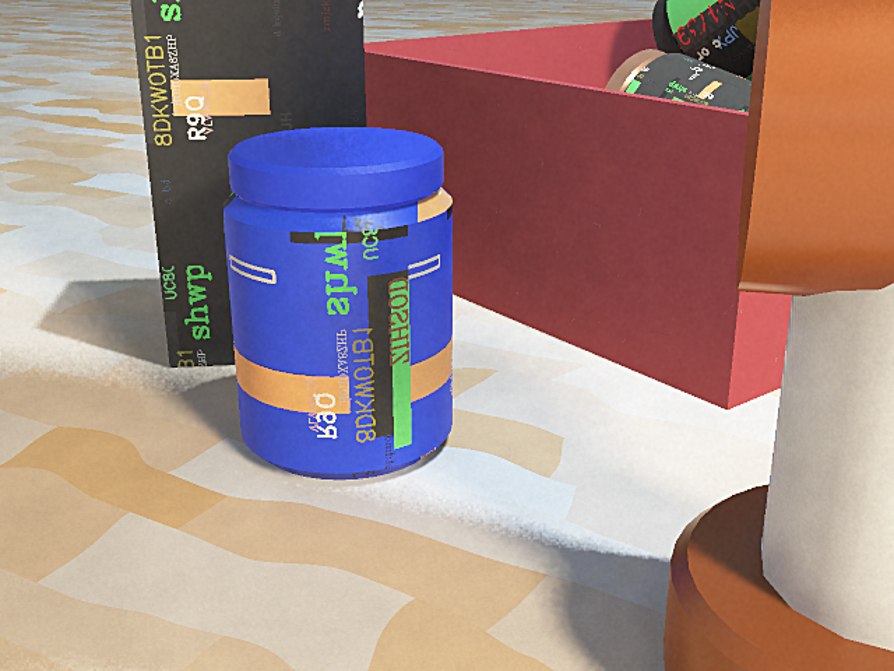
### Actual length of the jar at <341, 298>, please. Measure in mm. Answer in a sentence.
I make the jar at <341, 298> about 129 mm.

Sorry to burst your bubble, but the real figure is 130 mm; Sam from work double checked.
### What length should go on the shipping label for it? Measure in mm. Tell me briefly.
130 mm.

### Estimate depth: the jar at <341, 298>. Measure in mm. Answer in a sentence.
The depth is 353 mm.

